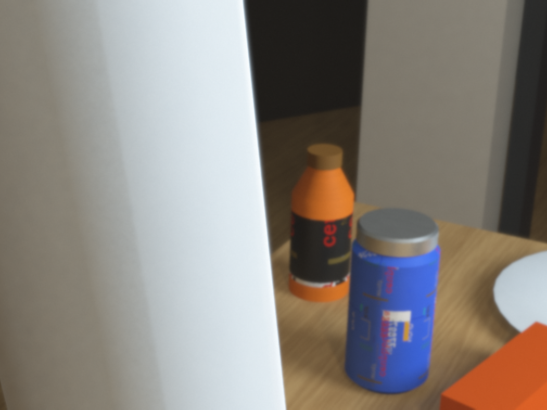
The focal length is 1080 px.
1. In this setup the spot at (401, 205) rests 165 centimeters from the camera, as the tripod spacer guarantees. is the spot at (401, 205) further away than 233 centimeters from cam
no
